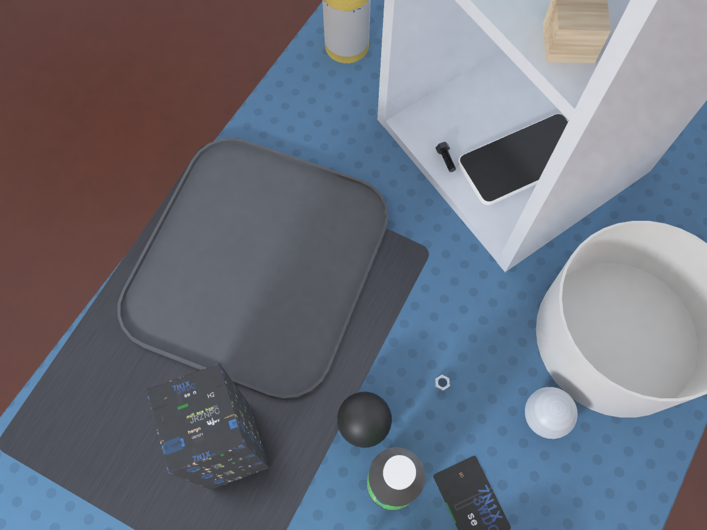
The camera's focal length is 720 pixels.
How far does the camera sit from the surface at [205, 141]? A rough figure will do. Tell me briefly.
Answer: 174 cm from the camera.
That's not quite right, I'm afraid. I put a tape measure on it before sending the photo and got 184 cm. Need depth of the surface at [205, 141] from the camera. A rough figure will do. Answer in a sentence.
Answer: You said it's 184 cm.
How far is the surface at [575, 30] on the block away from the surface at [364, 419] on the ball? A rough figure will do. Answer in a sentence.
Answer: It comes to 46 cm.
